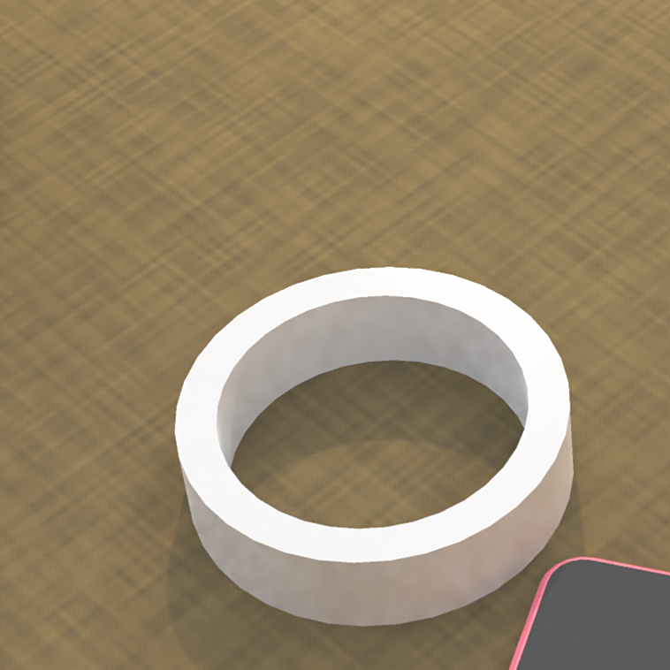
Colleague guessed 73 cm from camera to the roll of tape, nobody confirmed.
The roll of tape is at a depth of 63.9 cm.
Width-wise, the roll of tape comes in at 9.4 cm.
